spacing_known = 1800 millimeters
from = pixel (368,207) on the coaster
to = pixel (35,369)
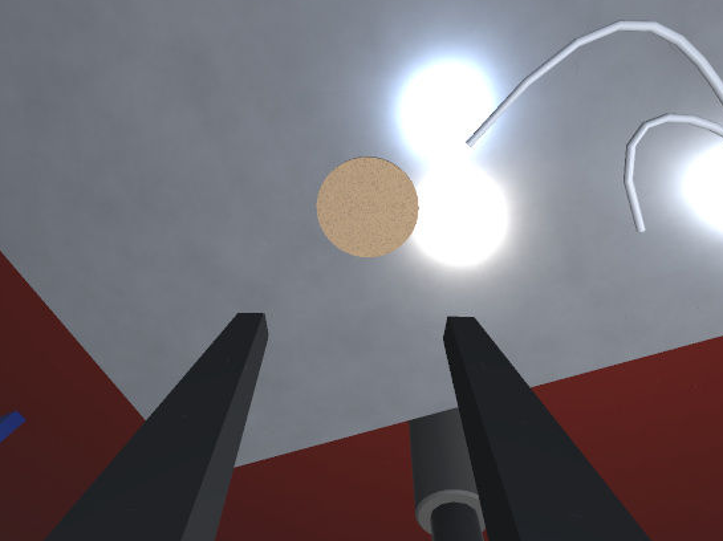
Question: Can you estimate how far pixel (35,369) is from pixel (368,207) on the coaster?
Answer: That's given as 1800 millimeters.

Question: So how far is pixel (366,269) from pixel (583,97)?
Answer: 239 millimeters

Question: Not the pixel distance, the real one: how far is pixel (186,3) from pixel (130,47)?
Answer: It comes to 62 millimeters.

